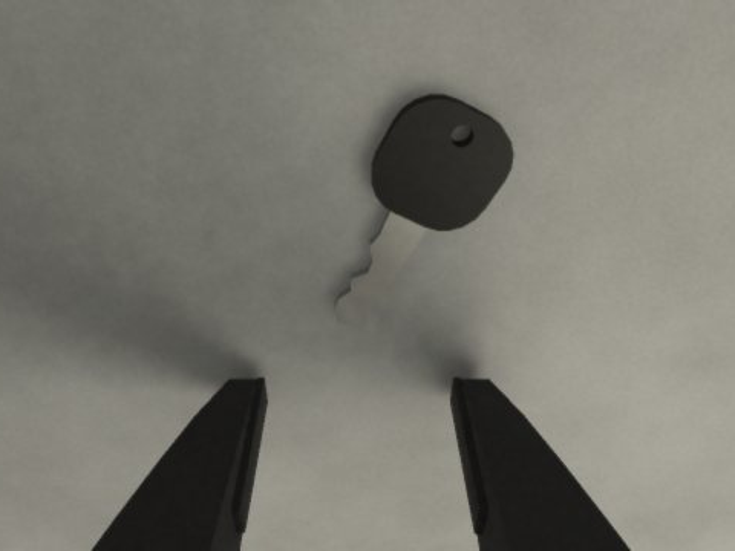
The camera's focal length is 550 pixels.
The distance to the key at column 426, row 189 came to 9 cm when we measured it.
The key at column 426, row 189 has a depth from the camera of 9 cm.
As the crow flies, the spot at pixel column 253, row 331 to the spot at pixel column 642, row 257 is 7 cm.
